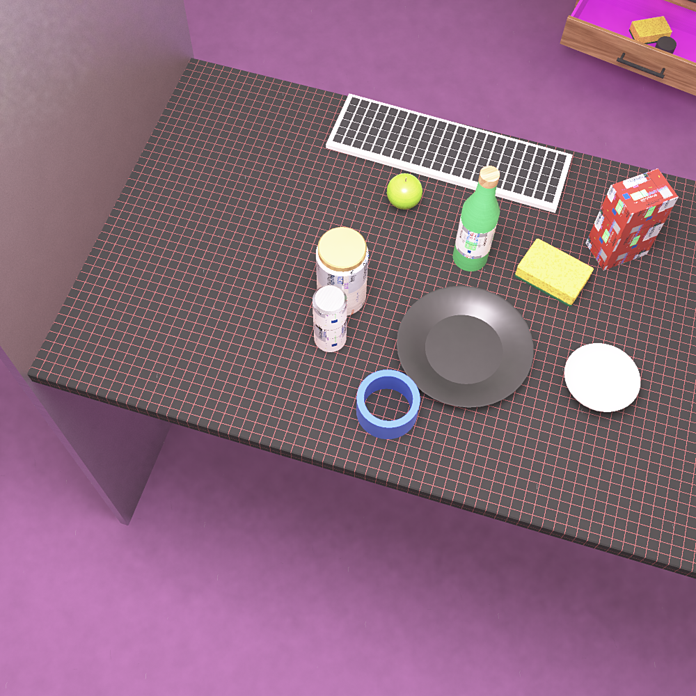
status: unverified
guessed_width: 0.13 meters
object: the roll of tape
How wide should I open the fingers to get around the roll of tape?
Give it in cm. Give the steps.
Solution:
Distance: about 141.3 cm
Opposite edges: (356, 404), (419, 404)
Apparent size = 419 - 356 = 63 px
Focal length: about 920 px
Real size = distance * apparent size / focal length = 141.3 * 63 / 920 = 9.7 cm
